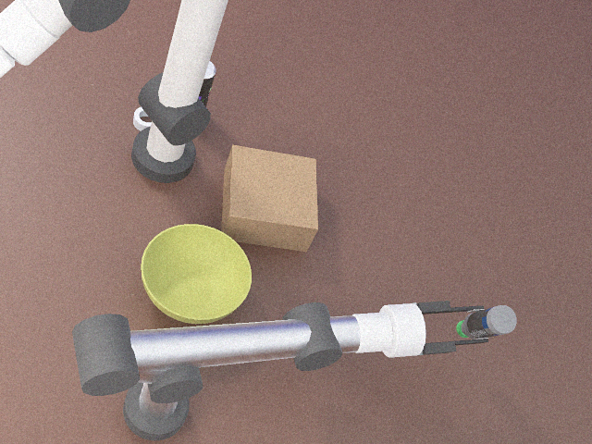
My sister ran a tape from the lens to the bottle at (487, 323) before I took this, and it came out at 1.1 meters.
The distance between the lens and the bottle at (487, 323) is 1.1 meters.
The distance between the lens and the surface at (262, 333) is 1 meter.
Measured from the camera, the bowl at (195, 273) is 1.2 meters away.
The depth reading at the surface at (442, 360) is 1.2 meters.
